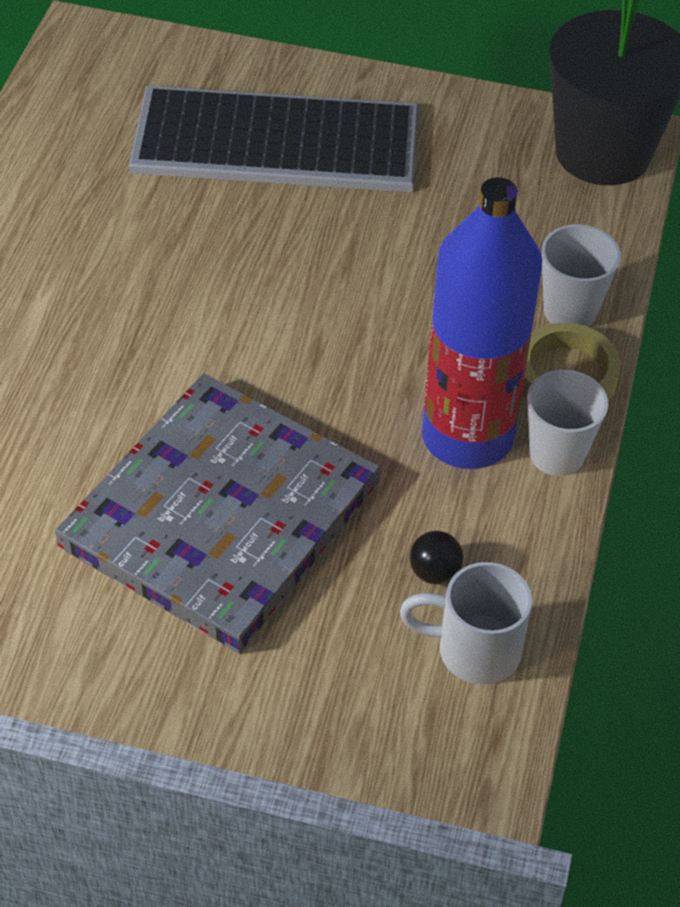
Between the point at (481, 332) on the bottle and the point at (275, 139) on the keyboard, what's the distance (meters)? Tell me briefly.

That's roughly 0.5 m.

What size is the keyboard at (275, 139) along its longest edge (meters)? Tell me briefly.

I'd put the keyboard at (275, 139) at 0.3 m.

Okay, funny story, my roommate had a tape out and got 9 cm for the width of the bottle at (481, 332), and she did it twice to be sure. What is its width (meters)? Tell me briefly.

The stated value is 0.09 m.

